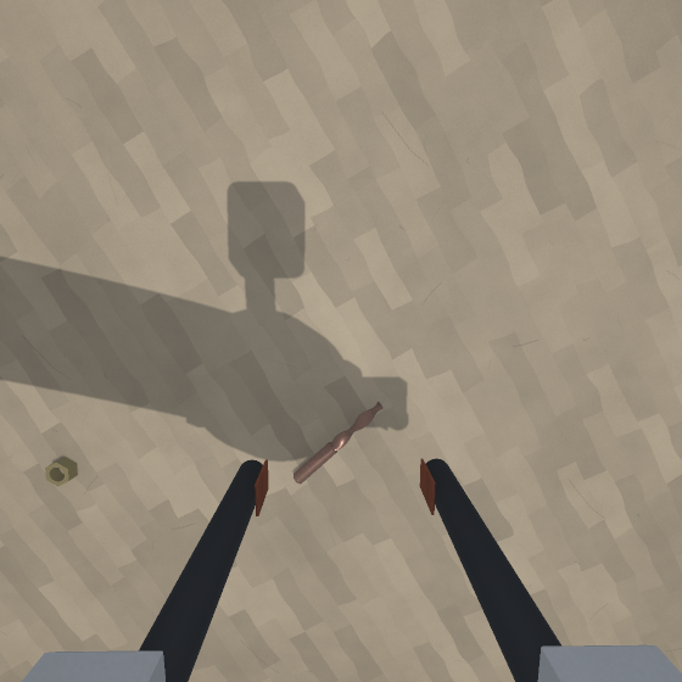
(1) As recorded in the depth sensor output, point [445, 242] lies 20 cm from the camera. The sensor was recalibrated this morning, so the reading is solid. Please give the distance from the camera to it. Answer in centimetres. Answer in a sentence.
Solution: That's 20 cm.
